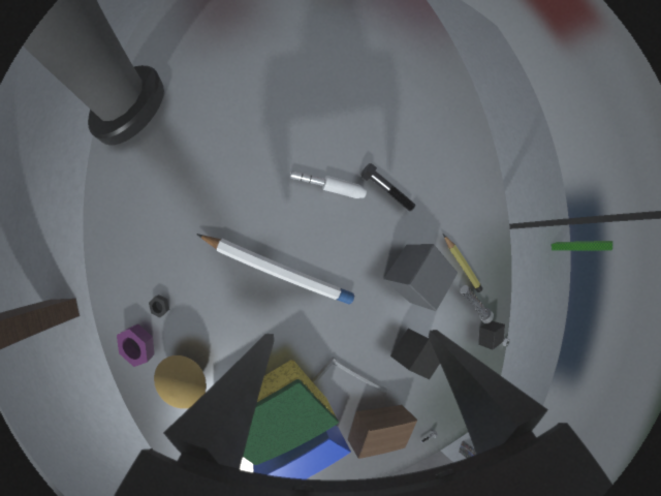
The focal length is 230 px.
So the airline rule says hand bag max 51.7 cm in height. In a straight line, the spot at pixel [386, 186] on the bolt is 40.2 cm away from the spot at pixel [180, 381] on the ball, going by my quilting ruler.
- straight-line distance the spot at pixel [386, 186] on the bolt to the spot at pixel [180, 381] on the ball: 40.2 cm
